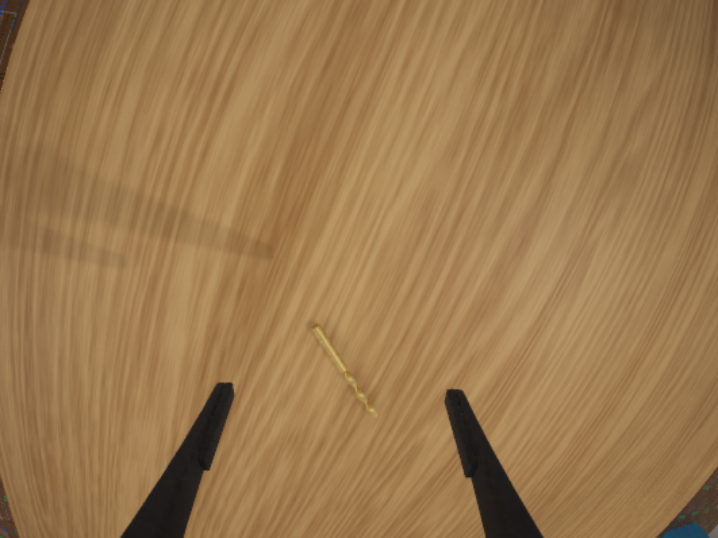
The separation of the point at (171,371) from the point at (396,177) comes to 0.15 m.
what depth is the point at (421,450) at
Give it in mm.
236 millimetres
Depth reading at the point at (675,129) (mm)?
190 millimetres
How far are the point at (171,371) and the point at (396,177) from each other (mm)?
150 millimetres
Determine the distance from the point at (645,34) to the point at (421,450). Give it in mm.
289 millimetres
